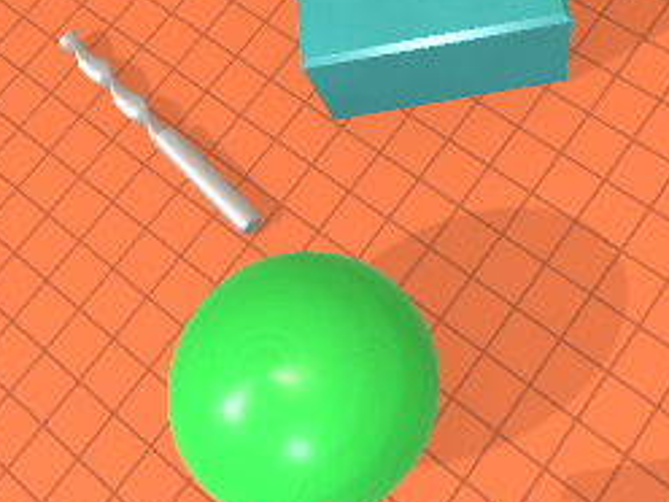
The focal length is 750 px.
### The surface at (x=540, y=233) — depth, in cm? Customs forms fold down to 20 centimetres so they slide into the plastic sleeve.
around 14.2 centimeters

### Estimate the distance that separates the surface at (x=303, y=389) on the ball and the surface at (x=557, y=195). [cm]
around 6.8 centimeters

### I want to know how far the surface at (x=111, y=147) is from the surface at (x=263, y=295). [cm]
around 7.7 centimeters

